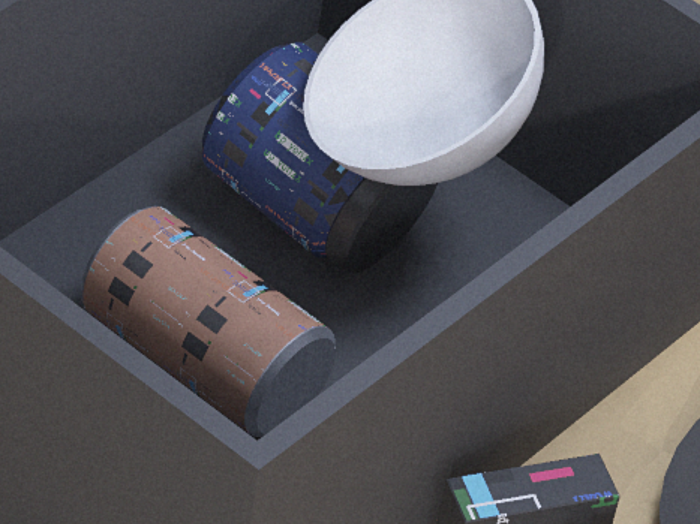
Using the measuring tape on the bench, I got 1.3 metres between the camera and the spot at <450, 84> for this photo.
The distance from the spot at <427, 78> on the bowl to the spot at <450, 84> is 0.01 metres.
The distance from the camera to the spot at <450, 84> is 1.3 metres.
